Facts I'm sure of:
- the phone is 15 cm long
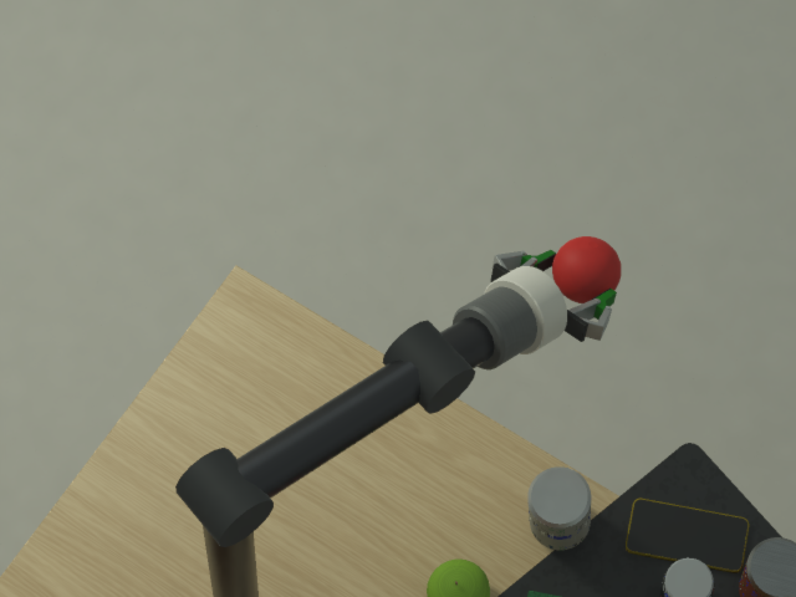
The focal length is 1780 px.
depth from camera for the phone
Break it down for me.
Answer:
Real size ≈ 15.0 cm (given)
Endpoints: (630, 524), (745, 546)
Size in the image = √((745 − 630)² + (546 − 524)²) = 117 px
Distance = focal length × real size ÷ size in the image = 1780 × 15.0 ÷ 117 = 228.2 cm
